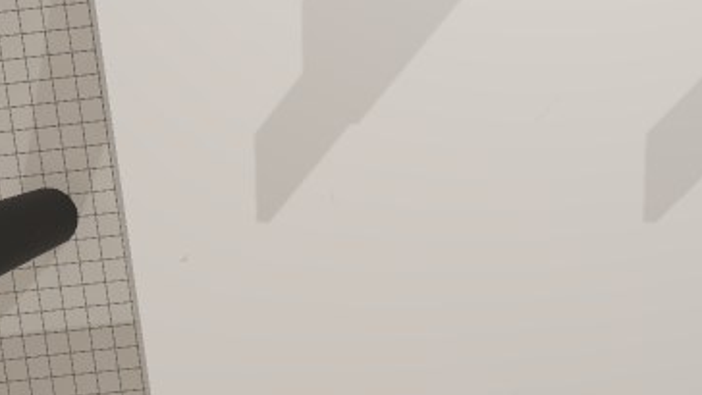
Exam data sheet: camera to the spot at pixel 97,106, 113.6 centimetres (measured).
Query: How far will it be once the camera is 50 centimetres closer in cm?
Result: Going by the figure you gave, it's 63.6 centimetres.
